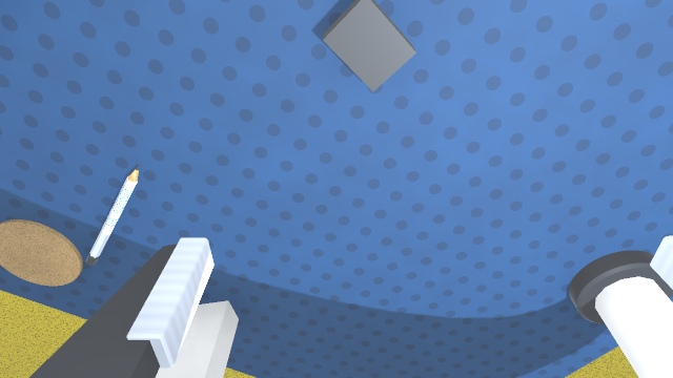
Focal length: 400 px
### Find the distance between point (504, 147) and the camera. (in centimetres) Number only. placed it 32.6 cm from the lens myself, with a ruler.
32.6

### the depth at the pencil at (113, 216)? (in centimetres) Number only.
36.5

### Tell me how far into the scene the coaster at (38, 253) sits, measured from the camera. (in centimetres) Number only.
40

